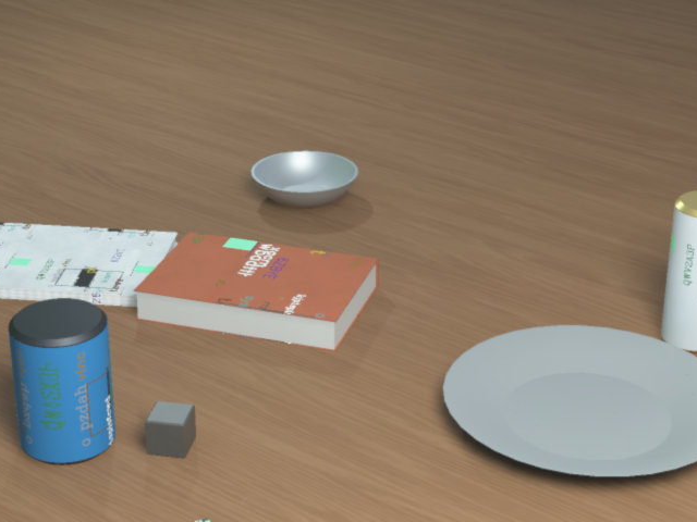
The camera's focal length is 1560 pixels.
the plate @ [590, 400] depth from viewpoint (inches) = 50.2
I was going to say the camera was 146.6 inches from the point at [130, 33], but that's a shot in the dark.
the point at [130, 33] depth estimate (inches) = 84.6
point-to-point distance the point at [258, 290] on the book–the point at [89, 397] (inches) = 10.2
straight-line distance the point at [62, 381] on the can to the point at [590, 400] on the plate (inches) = 16.8
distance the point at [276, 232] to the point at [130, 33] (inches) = 26.9
